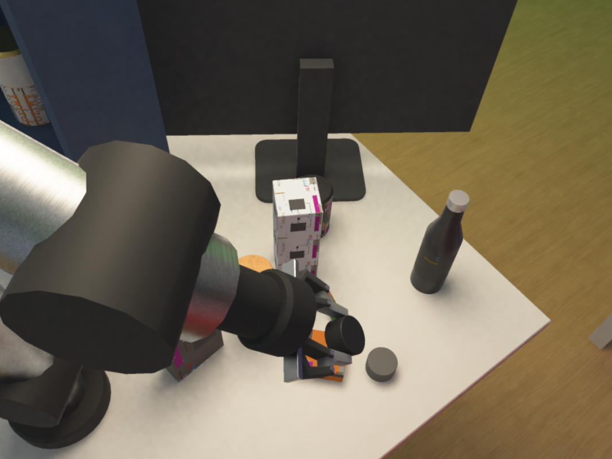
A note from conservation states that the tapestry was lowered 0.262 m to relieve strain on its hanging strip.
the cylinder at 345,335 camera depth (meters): 0.53
